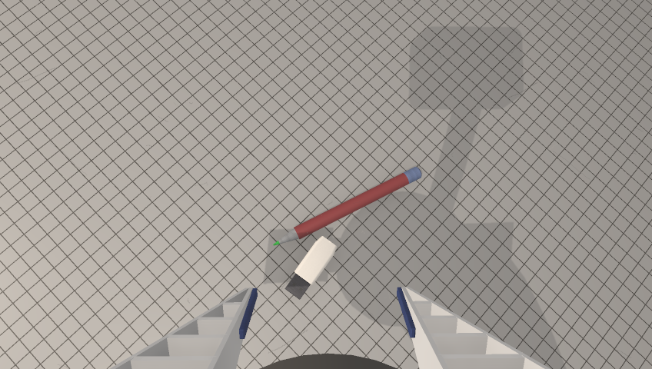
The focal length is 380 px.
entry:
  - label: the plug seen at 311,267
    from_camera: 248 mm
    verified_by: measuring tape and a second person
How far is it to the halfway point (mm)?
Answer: 124
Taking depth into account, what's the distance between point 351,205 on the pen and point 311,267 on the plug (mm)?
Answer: 49
